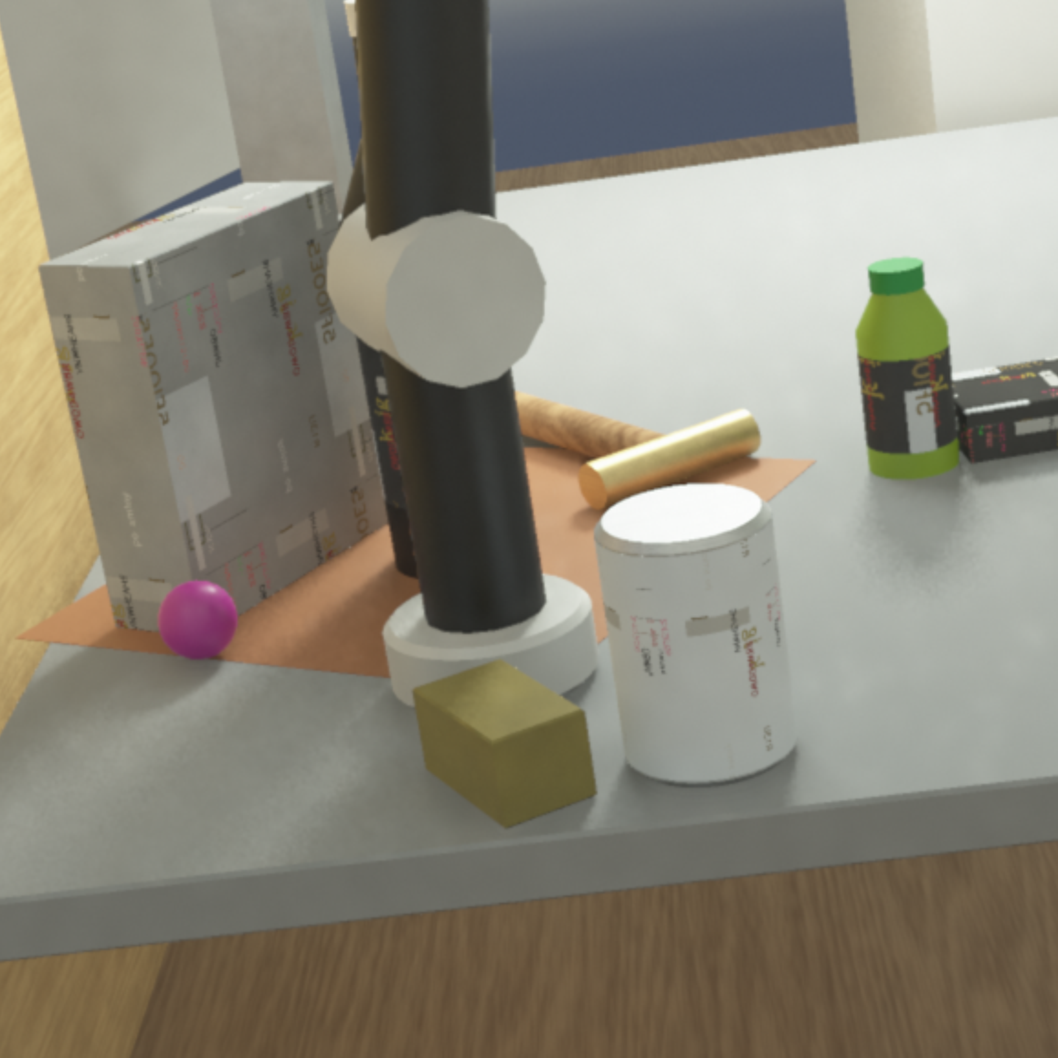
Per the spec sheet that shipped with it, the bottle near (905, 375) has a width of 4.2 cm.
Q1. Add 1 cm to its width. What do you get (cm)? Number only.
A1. 5.2

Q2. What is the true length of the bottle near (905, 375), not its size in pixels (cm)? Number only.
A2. 10.2

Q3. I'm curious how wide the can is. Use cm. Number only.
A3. 6.1

